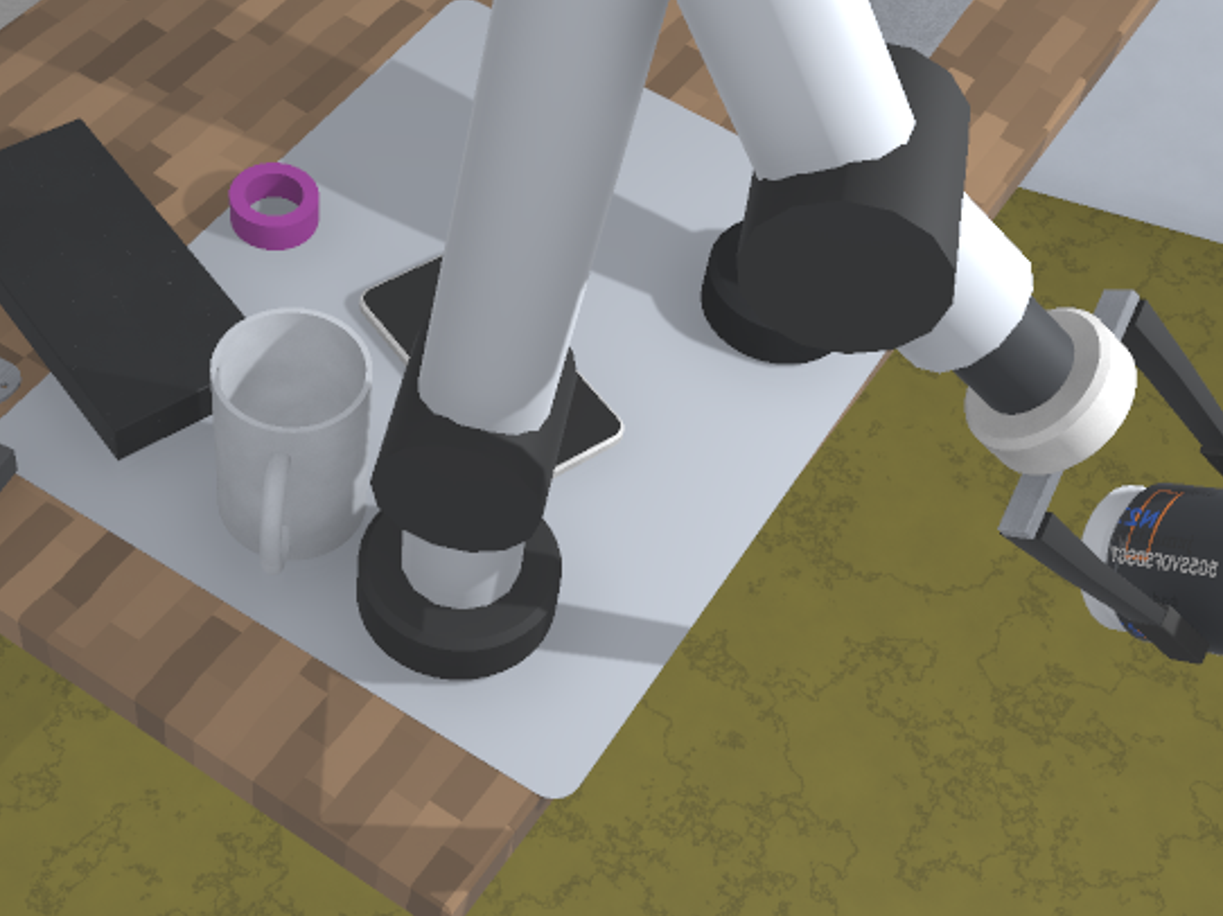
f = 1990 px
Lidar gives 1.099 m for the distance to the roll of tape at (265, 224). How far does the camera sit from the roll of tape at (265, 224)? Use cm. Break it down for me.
Depth ≈ 109.9 cm (given)
So the depth is 109.9 cm.
